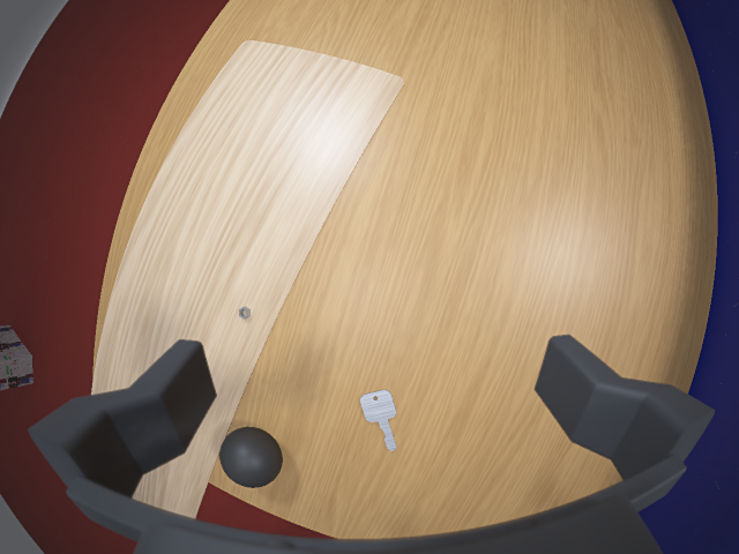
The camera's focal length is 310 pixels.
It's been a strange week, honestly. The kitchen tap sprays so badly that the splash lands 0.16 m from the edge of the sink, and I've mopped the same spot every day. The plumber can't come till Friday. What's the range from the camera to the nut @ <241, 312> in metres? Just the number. 0.261
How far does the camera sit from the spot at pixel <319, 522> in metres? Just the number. 0.25
